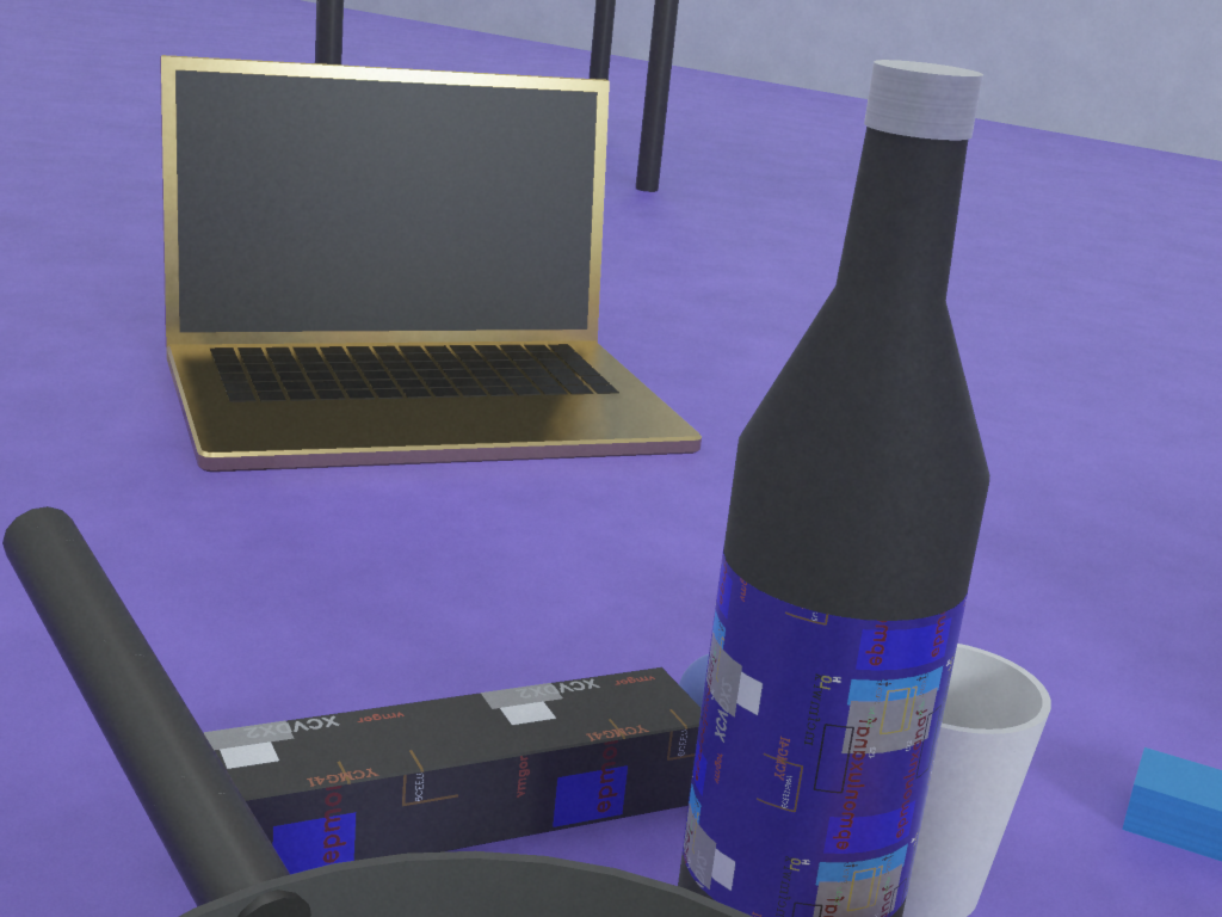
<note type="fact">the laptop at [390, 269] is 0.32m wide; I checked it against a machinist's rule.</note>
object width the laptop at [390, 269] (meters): 0.32
